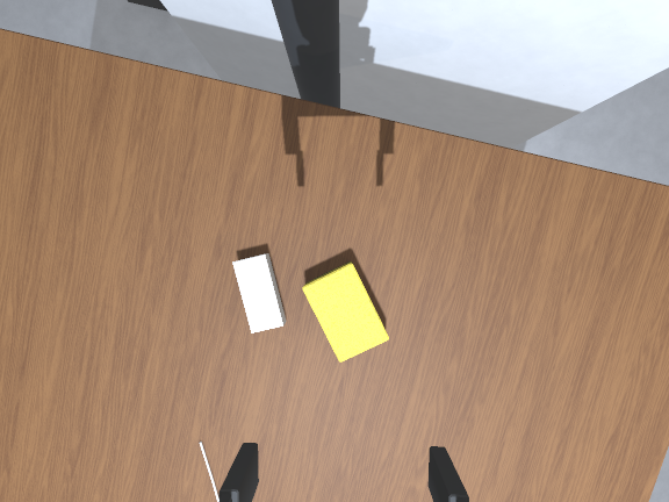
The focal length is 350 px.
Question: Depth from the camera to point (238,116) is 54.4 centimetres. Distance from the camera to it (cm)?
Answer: 54.4 cm.

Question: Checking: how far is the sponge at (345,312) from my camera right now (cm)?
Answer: Roughly 51.1 cm.

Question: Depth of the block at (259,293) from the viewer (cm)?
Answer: Roughly 52.3 cm.

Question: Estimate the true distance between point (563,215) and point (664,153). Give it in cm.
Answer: Roughly 161.3 cm.

